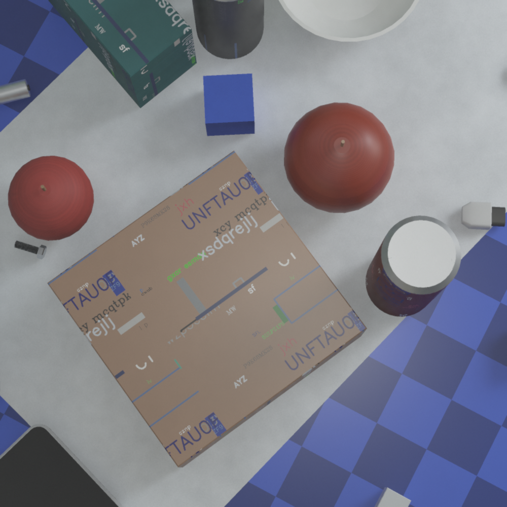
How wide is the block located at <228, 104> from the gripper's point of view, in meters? 0.037 meters
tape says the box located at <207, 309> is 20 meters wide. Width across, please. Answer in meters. It looks closer to 0.166 meters, so I'd double-check that 20 meters.
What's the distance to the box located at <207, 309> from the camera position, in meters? 0.92 meters
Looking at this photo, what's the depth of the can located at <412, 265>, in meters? 0.847 meters
